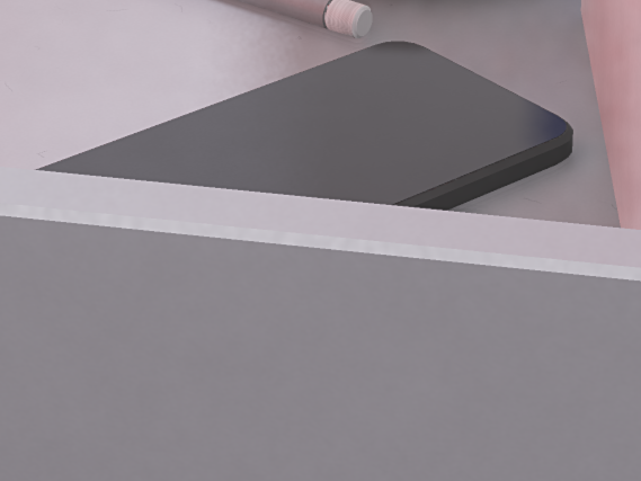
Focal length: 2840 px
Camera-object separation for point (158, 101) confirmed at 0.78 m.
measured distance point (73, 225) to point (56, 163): 0.42 m
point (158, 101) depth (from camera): 0.78 m
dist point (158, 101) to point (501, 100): 0.09 m
